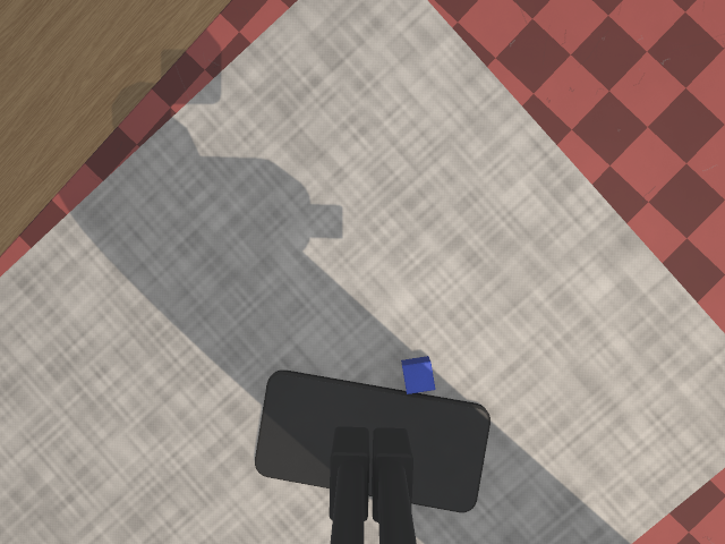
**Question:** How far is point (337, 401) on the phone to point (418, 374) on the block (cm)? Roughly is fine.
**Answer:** 6 centimetres

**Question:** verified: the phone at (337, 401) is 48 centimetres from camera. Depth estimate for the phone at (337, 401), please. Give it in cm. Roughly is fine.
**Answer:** 48 centimetres

